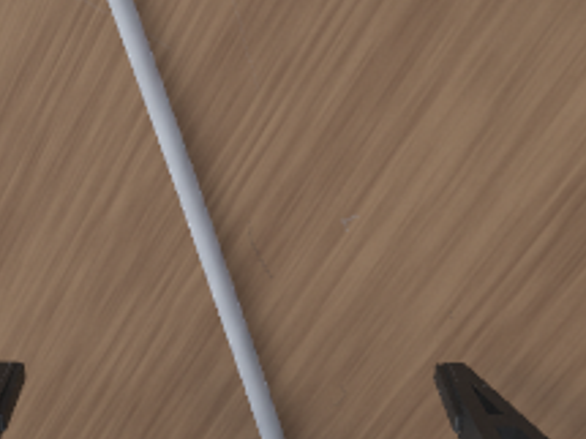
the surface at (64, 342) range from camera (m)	0.19
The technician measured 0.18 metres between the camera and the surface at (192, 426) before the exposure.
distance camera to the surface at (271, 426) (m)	0.17
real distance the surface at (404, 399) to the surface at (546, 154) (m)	0.06
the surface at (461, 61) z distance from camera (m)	0.15
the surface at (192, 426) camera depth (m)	0.18
